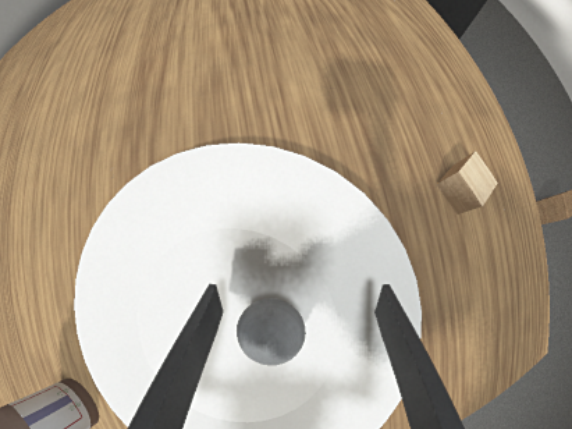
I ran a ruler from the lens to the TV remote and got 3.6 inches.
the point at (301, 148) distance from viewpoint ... 7 inches
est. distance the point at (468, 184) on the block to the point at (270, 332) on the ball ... 6 inches
